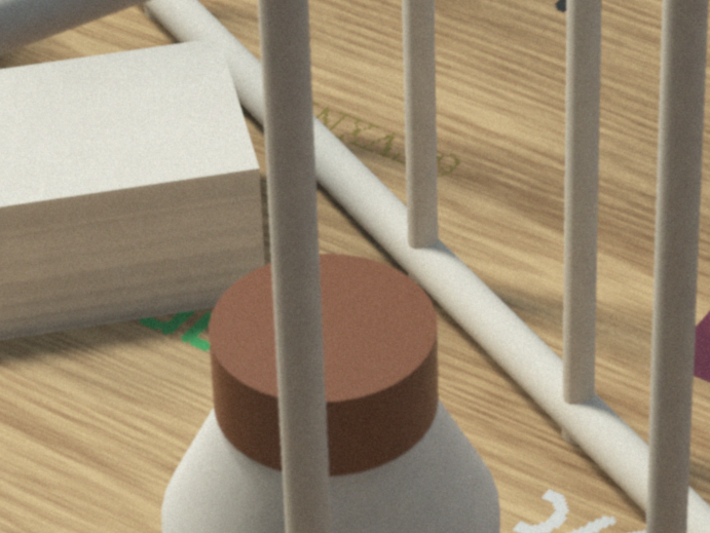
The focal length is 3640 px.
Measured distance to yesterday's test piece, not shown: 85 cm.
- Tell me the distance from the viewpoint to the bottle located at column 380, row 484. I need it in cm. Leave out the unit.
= 47.7
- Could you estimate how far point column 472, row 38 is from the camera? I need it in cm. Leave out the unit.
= 70.8
